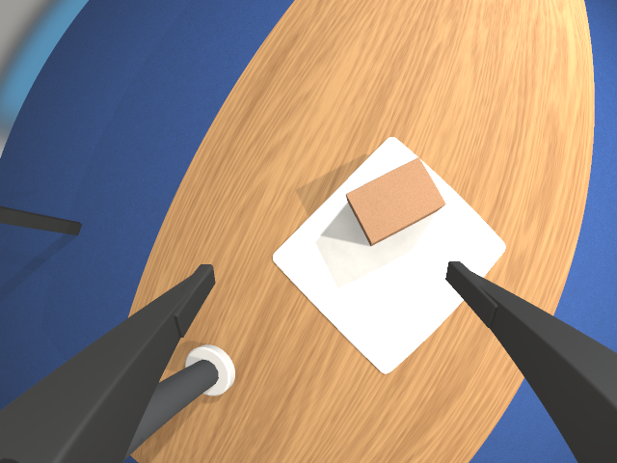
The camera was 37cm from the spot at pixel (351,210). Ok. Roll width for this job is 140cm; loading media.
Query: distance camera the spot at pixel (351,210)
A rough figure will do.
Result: 37cm
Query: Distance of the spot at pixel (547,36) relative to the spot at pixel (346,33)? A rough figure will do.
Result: 39cm
